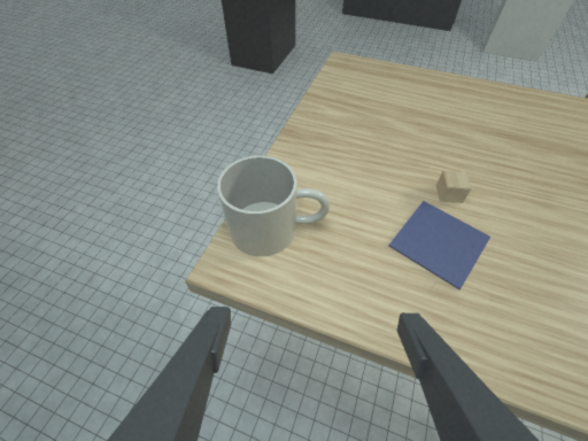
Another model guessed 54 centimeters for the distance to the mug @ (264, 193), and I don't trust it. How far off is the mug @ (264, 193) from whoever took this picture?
40.8 centimeters
